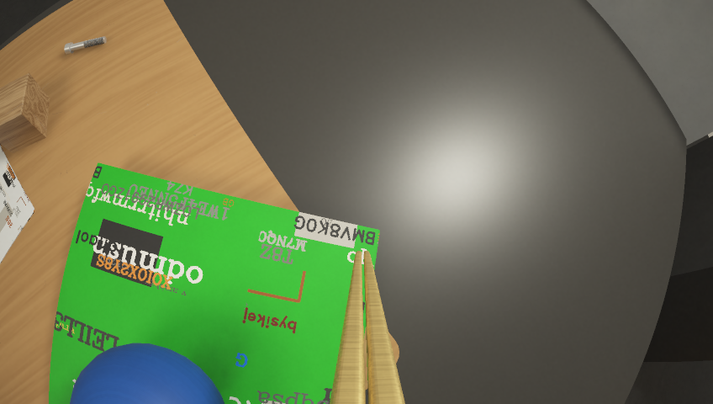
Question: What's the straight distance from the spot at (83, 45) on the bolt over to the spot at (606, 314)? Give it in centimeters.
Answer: 49.5

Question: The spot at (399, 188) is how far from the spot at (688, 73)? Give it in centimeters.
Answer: 63.8

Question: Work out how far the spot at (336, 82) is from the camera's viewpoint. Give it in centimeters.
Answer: 22

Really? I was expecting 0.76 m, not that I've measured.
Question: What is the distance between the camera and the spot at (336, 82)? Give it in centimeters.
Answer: 22

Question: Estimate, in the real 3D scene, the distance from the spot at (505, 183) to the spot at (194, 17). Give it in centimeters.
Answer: 27.5

